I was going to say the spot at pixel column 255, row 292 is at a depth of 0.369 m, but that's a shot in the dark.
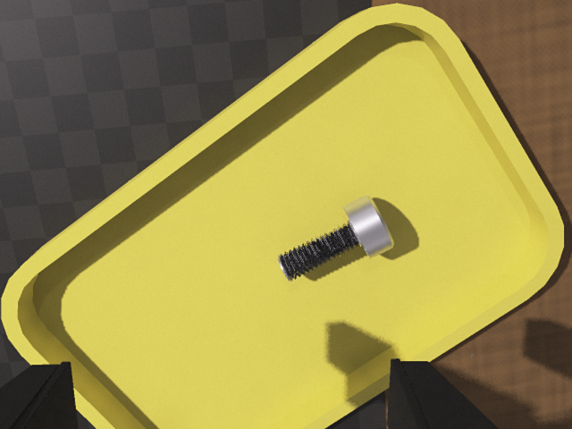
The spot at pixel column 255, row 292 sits 0.225 m from the camera.
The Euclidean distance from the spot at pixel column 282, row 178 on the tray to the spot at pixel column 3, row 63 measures 0.111 m.
